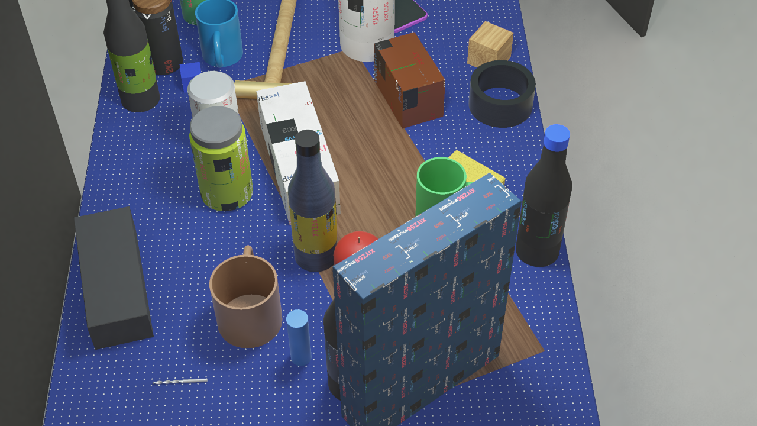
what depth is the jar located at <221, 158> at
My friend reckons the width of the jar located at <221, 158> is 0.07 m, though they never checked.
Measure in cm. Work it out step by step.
True size: about 7.2 cm
Edges: (195, 163), (247, 153)
Size in the image = sqrt((247 - 195)^2 + (163 - 153)^2) = 53 px
Focal length: about 1110 px
Distance = focal length * true size / size in the image = 1110 * 7.2 / 53 = 150.8 cm
